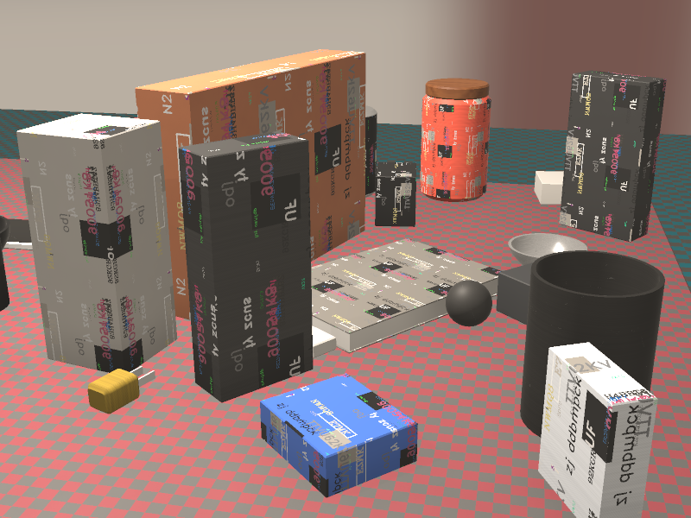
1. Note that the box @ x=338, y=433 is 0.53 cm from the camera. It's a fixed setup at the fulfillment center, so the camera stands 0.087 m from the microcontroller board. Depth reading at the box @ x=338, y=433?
I think there's been a mix-up: it looks like 0.529 m, not 0.53 cm.
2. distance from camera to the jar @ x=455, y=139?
About 1.056 m.
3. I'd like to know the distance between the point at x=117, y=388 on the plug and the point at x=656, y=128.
About 0.627 m.
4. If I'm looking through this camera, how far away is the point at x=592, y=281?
About 0.606 m.
